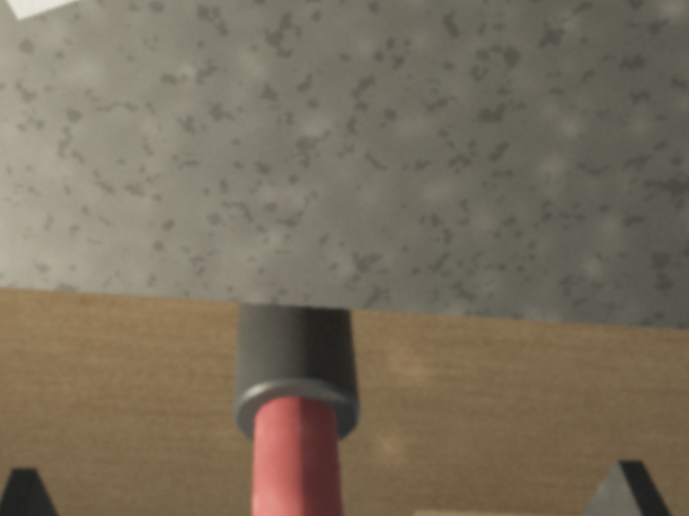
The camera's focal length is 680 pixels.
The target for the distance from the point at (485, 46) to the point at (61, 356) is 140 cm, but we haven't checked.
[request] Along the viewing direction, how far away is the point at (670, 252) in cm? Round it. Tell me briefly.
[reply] Approximately 41 cm.
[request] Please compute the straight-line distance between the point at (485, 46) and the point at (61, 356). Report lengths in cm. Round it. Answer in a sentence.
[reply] They're about 144 cm apart.
